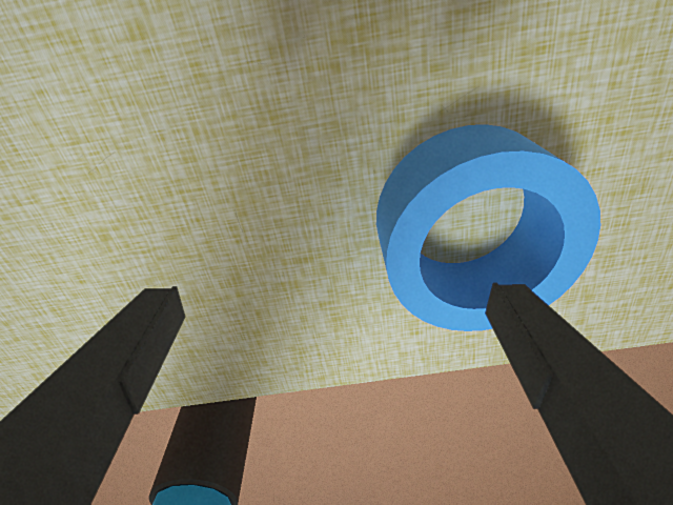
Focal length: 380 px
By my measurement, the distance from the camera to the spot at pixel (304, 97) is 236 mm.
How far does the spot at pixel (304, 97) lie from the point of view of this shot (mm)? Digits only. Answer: 236
